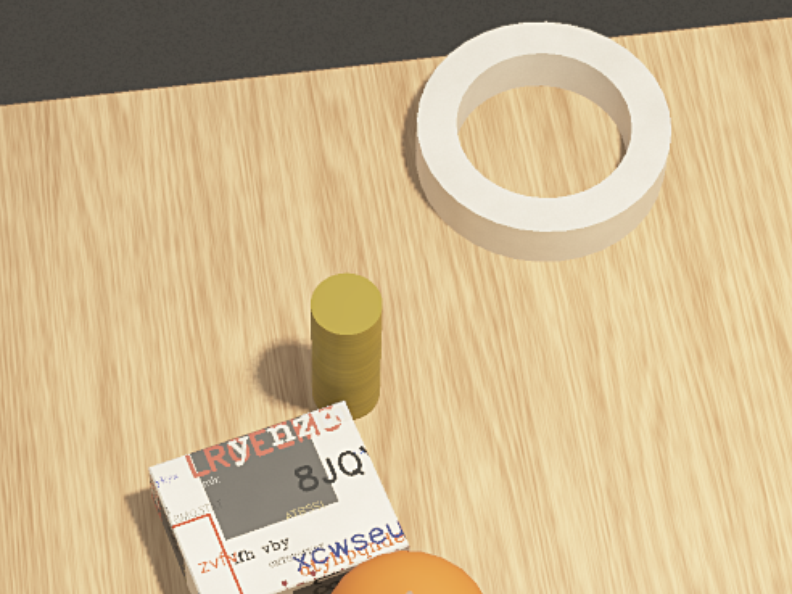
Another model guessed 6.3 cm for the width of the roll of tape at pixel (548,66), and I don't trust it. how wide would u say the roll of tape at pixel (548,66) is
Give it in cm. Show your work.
Distance ≈ 115.8 cm
Edge pixels: (416, 142), (668, 142)
Size in pixels = 668 - 416 = 252 px
Focal length ≈ 2690 px
True size = distance × size in pixels / focal length = 115.8 × 252 / 2690 = 10.8 cm
